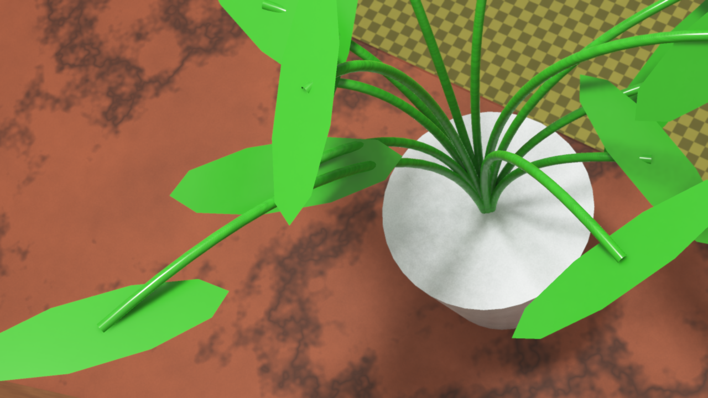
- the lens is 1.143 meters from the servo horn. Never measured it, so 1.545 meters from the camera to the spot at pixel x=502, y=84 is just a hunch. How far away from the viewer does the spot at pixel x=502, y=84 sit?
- 1.474 meters
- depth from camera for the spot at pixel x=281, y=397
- 0.692 meters
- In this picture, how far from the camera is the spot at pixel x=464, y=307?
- 0.591 meters
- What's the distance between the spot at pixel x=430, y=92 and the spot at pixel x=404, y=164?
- 0.25 meters
